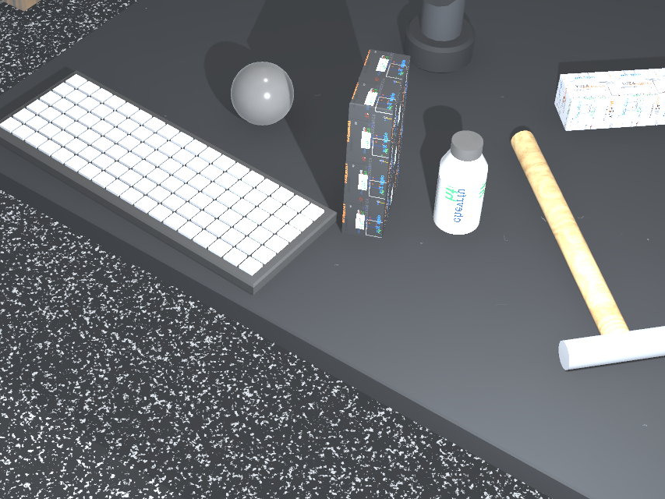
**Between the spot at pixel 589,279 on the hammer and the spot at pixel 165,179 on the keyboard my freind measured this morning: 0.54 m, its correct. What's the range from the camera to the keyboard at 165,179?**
1.64 m

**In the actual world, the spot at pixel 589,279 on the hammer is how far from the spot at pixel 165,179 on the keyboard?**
0.54 m

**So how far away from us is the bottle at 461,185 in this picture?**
1.56 m

